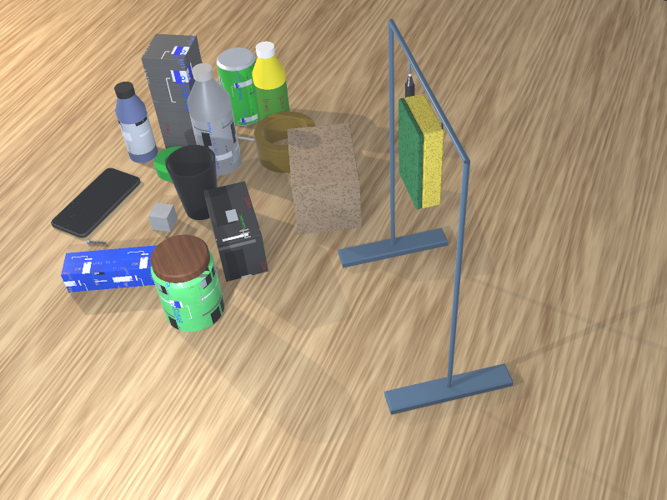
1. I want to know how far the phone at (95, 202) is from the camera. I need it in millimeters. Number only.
1291
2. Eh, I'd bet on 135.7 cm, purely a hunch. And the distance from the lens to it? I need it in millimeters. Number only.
1291
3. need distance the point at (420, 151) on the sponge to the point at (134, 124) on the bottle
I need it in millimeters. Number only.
654
